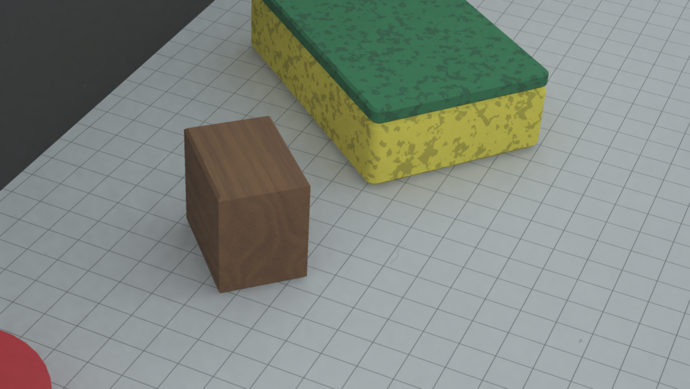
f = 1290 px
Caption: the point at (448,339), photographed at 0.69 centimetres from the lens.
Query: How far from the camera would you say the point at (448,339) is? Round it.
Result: Roughly 39 centimetres. The 0.69 centimetres figure must have the wrong number or unit.
